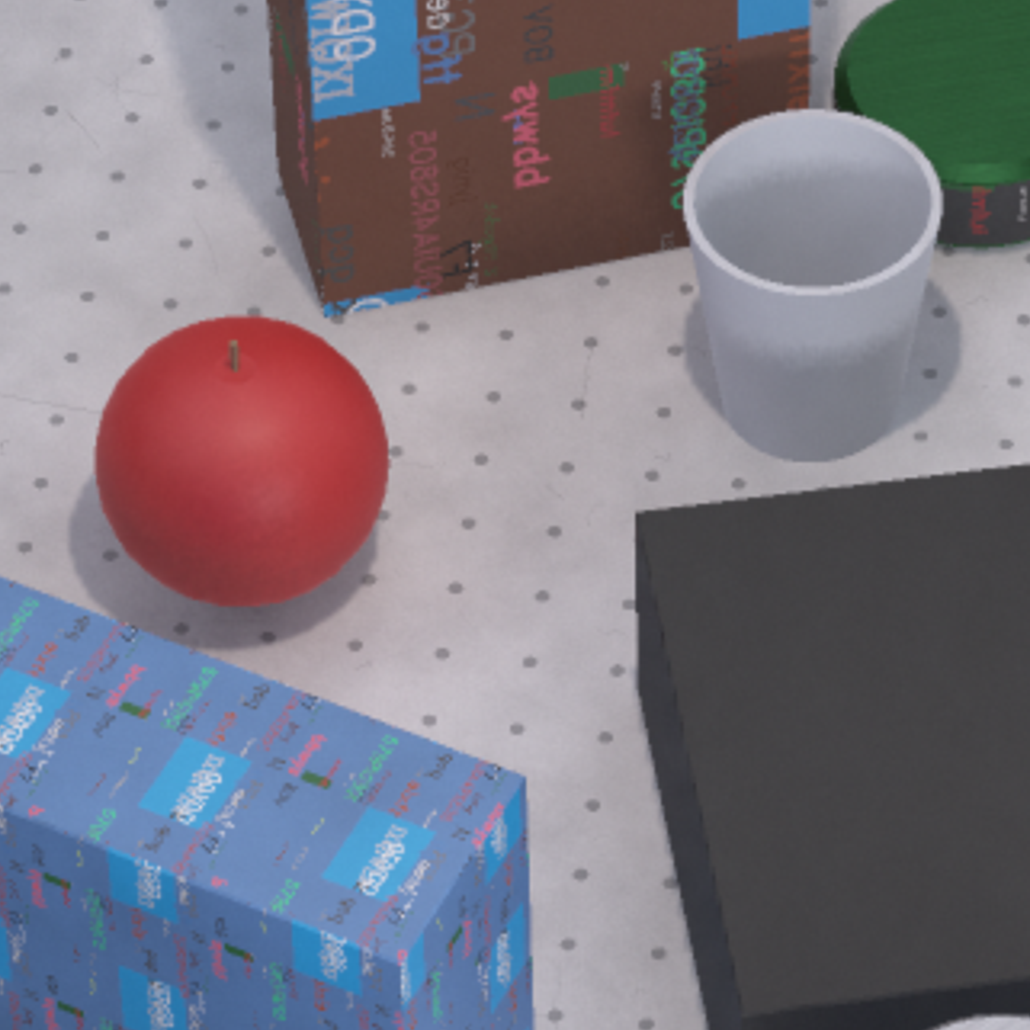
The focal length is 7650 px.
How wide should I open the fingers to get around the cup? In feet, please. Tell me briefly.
The span of the cup from edge to edge is 0.2 feet.
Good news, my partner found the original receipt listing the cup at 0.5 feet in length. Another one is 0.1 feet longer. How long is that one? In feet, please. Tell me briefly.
That comes to 0.6 feet.
